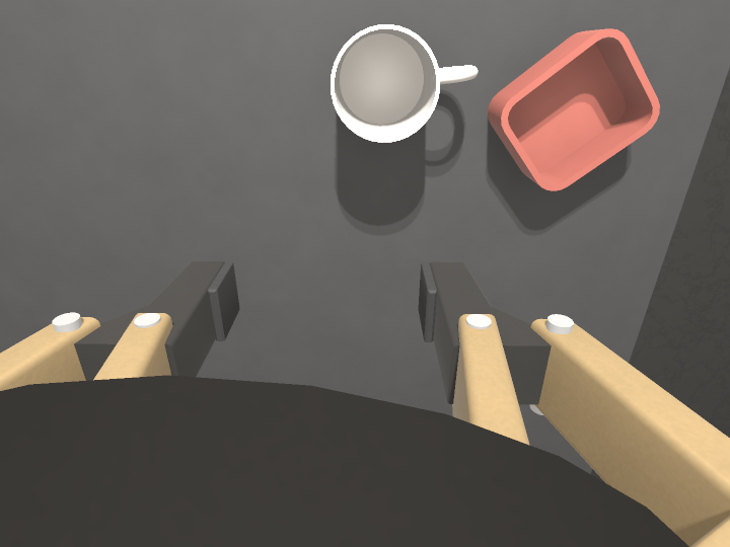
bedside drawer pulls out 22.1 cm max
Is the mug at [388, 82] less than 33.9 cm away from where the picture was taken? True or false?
False
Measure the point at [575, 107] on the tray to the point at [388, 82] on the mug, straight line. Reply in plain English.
A straight line from the point at [575, 107] on the tray to the point at [388, 82] on the mug would be 18.1 cm long.
